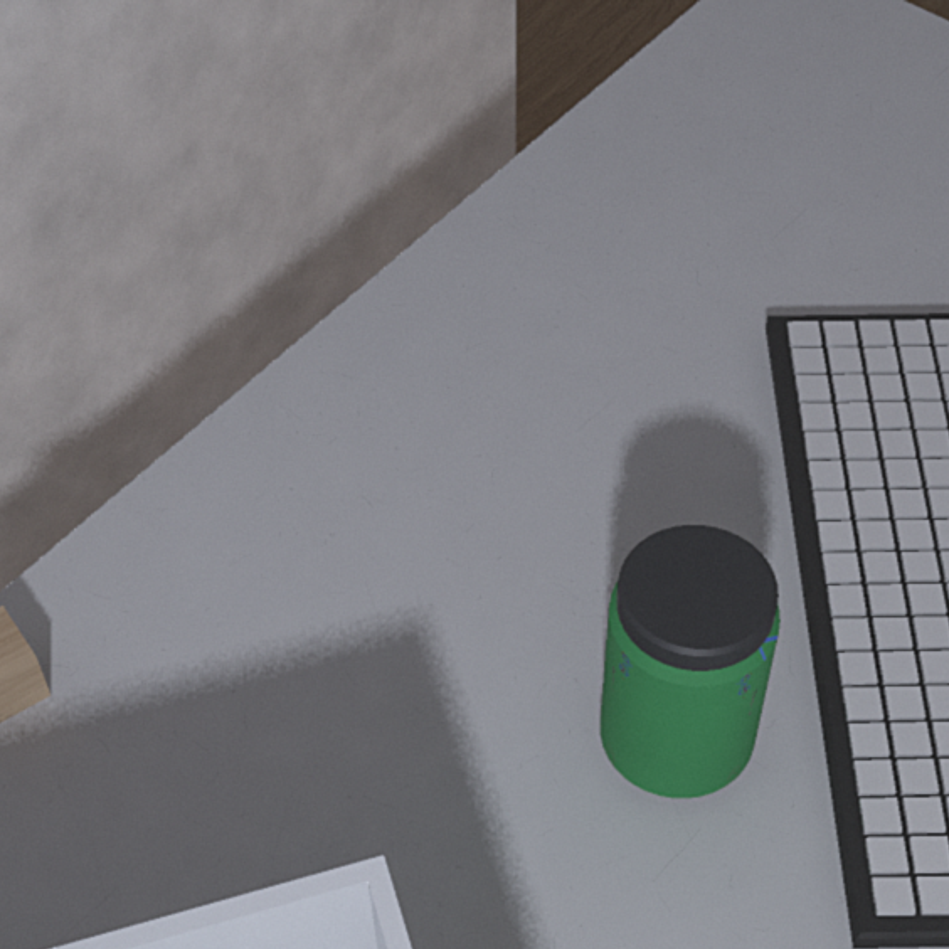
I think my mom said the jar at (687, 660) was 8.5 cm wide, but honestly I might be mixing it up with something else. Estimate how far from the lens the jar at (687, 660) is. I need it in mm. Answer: 722
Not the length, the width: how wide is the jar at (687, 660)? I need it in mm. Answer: 68
